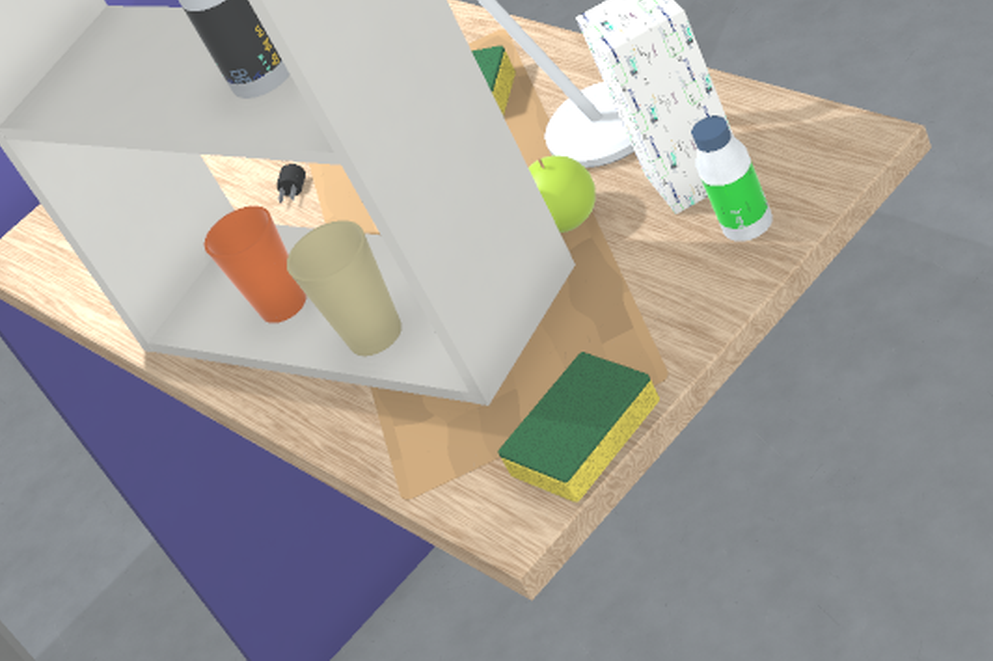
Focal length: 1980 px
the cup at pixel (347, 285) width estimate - 0.2 ft
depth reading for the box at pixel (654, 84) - 5.4 ft
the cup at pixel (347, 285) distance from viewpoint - 5.4 ft
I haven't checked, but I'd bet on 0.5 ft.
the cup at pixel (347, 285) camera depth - 5.4 ft
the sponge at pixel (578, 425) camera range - 5 ft
